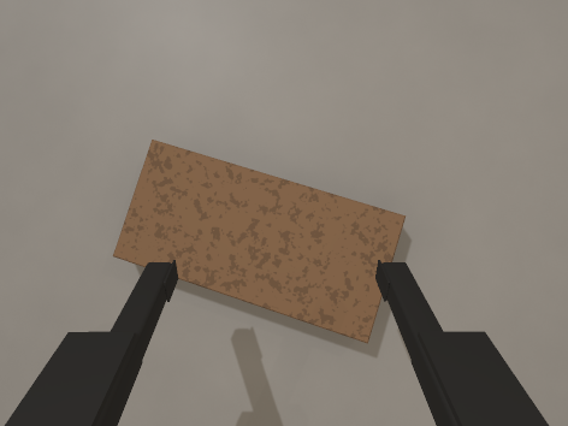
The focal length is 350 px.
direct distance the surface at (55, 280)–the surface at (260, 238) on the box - 133 mm.
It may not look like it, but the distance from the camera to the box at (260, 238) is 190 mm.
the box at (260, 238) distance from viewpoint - 190 mm.
